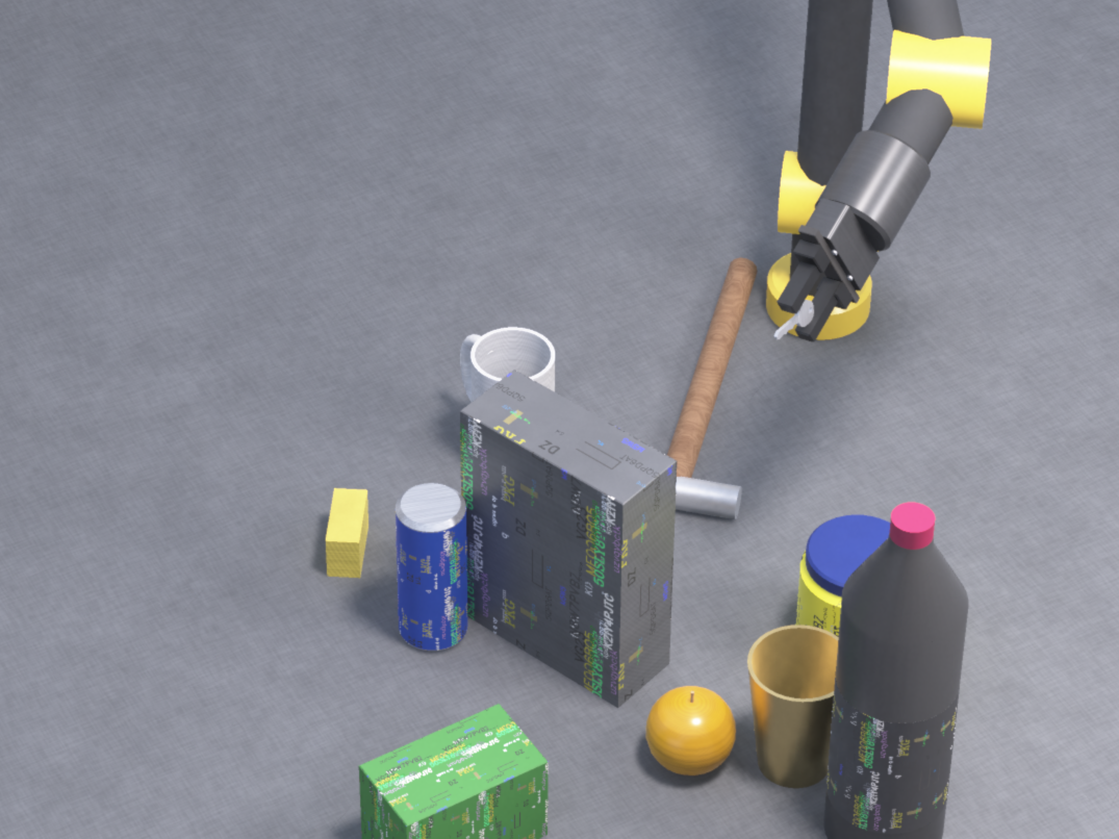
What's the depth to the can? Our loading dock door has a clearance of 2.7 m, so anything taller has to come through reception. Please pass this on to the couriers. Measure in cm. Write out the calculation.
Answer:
Physical size ≈ 5.2 cm
Edge pixels: (396, 567), (466, 566)
Apparent size = √((466 − 396)² + (567 − 566)²) = 70 px
Focal length ≈ 3730 px
Distance = focal length × physical size / apparent size = 3730 × 5.2 / 70 = 277.1 cm
